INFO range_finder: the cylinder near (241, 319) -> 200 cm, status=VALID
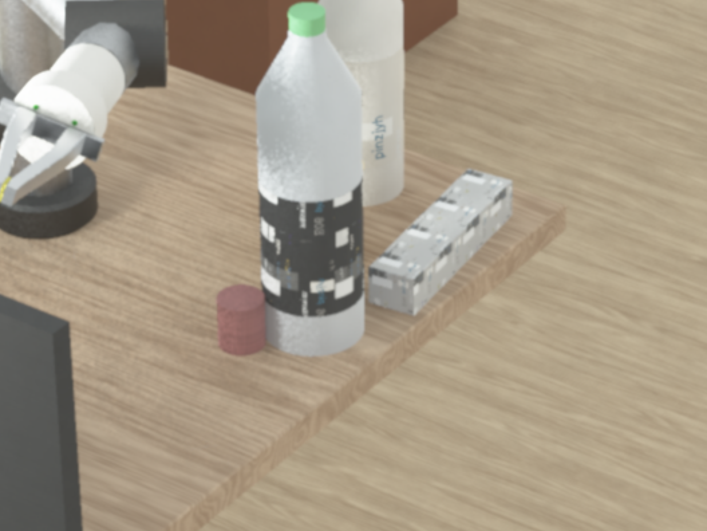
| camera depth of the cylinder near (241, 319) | 200 cm |
